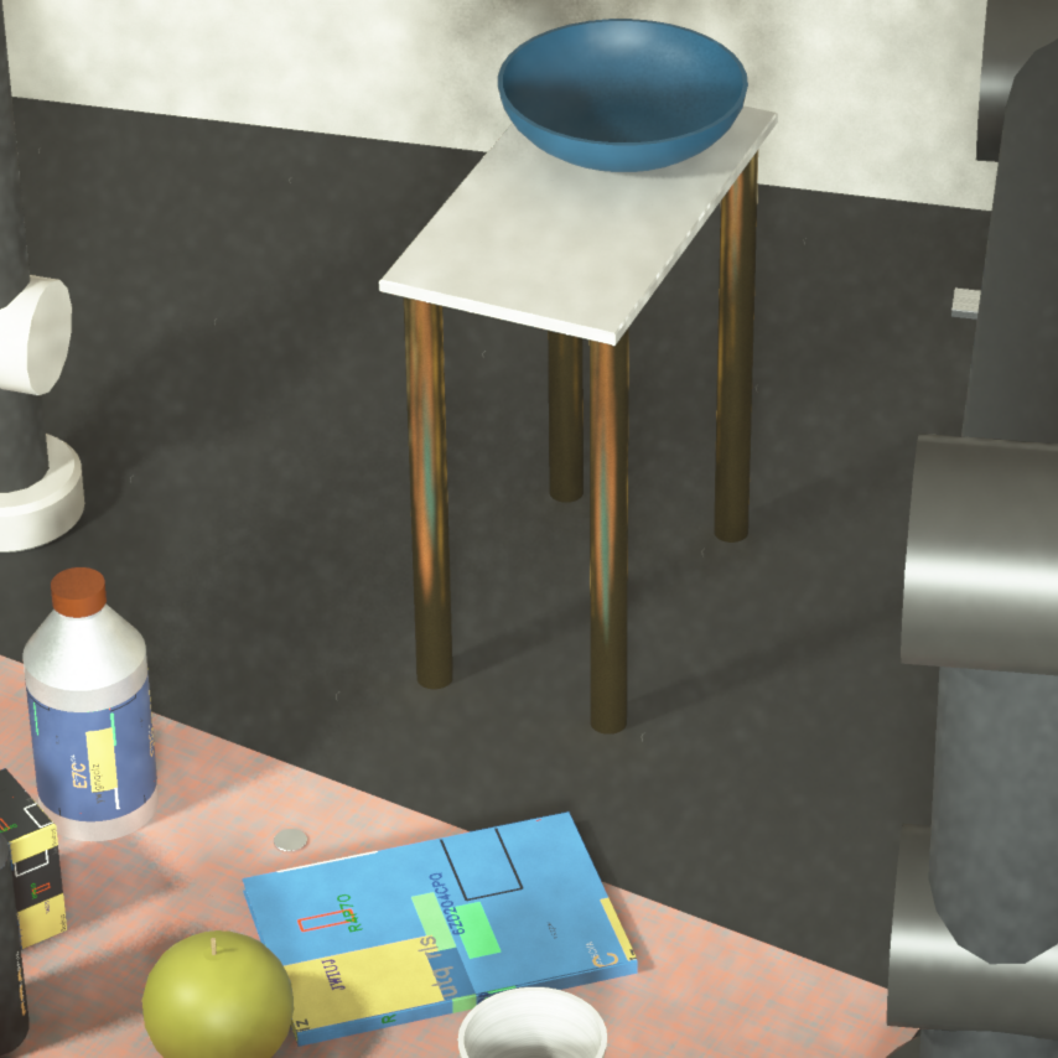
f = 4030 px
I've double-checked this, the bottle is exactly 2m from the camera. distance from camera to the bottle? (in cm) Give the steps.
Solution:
Distance from the camera = 200.0 cm (from the question)
So the depth is 200.0 cm.
